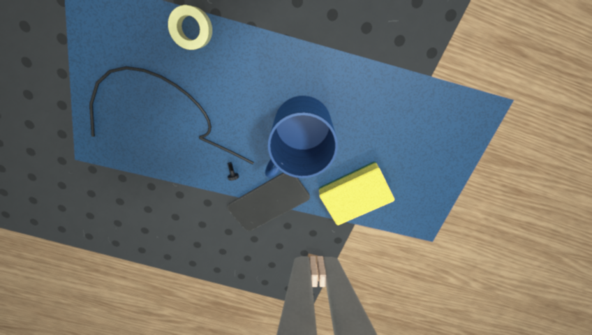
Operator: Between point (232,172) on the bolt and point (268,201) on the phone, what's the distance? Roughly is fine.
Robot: Estimated: 0.08 m.
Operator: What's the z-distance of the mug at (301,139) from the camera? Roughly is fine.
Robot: 0.49 m or so.
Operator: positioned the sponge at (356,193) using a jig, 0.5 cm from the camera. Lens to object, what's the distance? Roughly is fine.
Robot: Roughly 0.5 m. The 0.5 cm figure must have the wrong number or unit.
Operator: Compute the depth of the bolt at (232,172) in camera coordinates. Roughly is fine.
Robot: It's about 0.51 m away.
